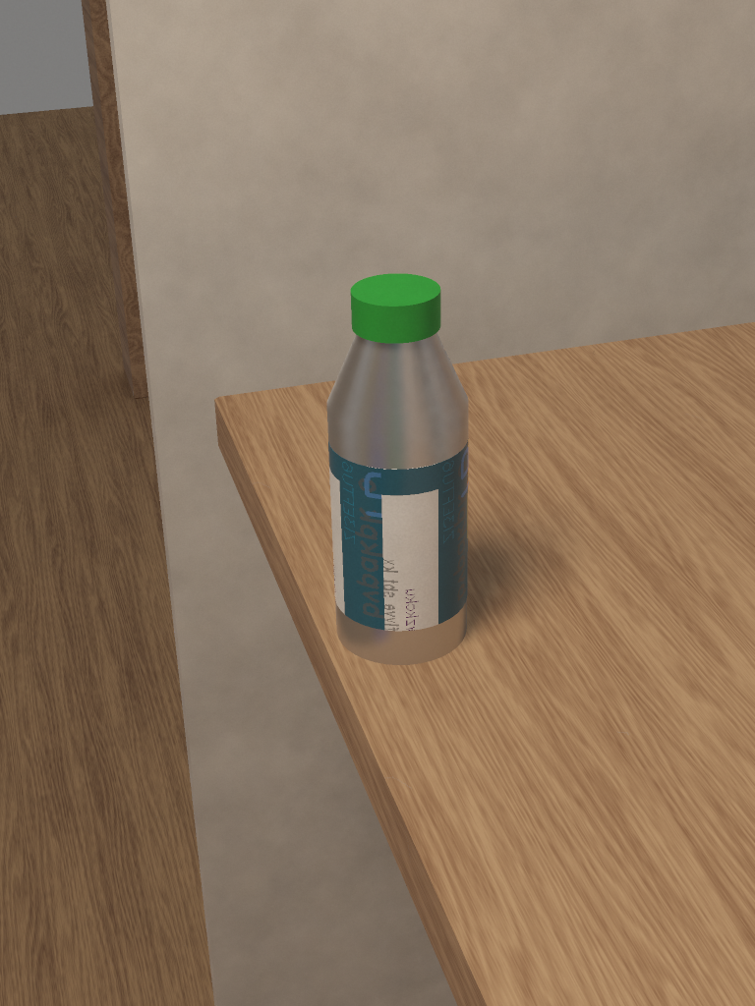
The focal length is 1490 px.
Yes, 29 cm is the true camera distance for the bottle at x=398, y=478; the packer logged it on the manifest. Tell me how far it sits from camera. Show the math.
Distance from the camera ~ 29.0 cm (your figure)
So the depth is 29.0 cm.
